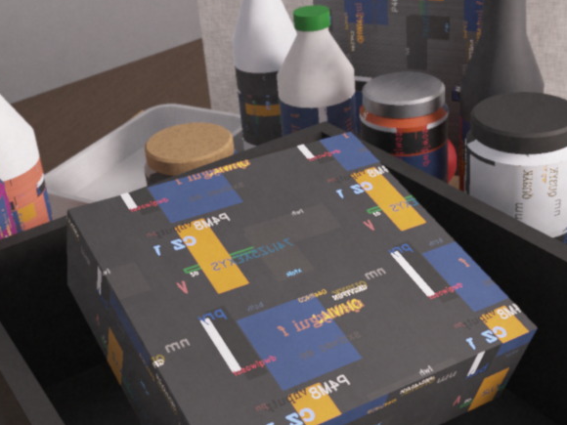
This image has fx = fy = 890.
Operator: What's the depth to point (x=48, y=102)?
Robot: 3314mm
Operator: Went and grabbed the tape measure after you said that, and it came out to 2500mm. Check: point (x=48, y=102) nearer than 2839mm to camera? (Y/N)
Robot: Y
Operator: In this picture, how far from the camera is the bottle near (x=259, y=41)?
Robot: 595mm
